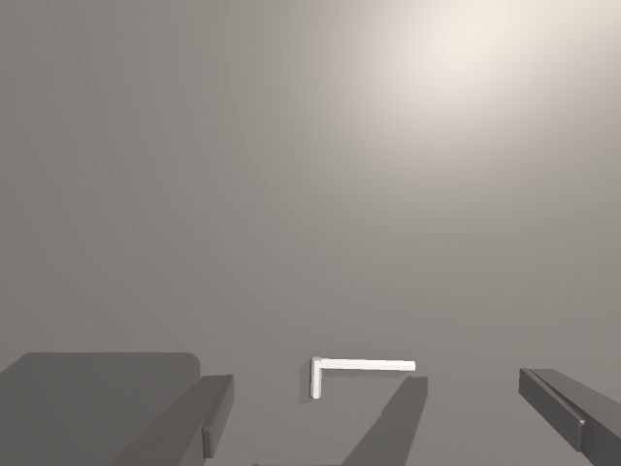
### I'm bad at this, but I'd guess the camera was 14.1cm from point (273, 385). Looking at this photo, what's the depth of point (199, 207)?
Maybe 15.3cm.

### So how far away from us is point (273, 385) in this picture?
Point (273, 385) sits about 16.2cm away.

